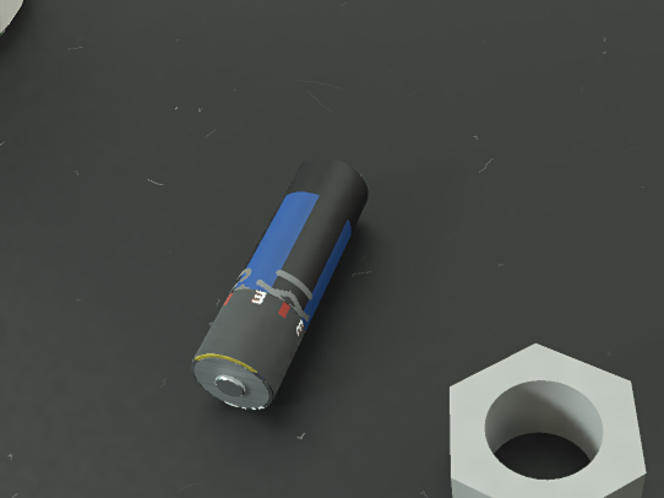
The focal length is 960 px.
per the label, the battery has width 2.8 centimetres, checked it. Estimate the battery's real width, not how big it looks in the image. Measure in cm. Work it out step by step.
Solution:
Physical size ≈ 2.8 cm (given)
There's nothing to calculate: the width is 2.8 cm.
